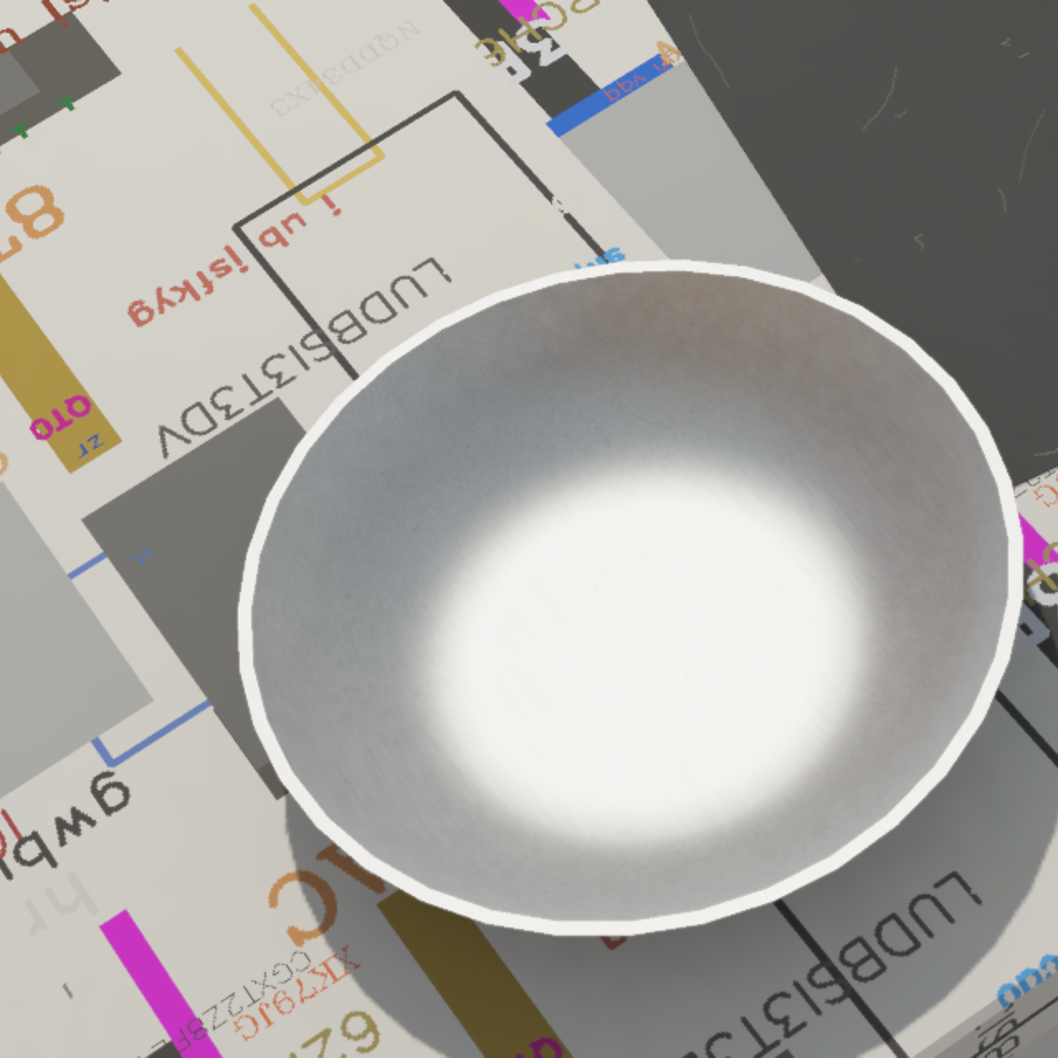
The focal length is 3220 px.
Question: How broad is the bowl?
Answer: 17.3 centimeters

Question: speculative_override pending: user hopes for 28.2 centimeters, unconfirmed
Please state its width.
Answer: 17.3 centimeters

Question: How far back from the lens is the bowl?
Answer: 74.2 centimeters

